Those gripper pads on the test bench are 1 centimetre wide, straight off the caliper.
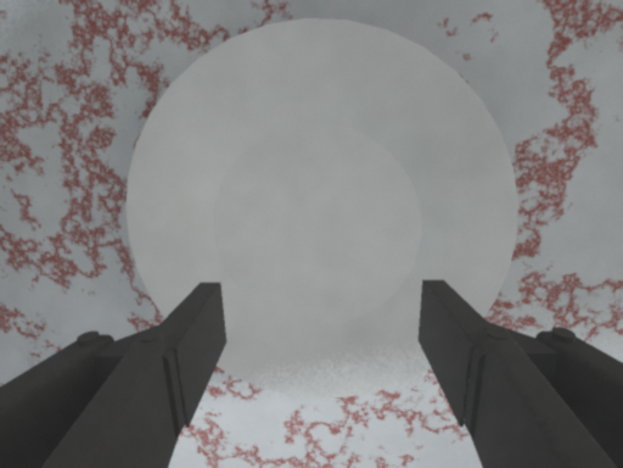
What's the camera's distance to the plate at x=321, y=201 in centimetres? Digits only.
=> 20.1
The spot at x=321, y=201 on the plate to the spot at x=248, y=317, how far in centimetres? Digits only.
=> 9.1
